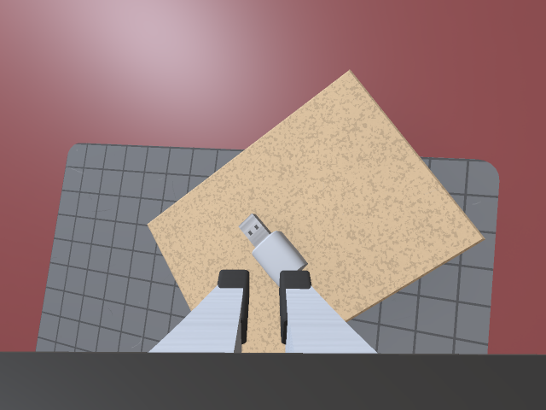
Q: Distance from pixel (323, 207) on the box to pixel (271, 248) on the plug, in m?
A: approx. 0.027 m
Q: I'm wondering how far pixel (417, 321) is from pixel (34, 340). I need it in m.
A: approx. 0.272 m
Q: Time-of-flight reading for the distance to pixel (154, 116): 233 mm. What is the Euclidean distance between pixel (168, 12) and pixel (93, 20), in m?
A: approx. 0.065 m
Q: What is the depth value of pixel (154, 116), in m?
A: 0.233 m
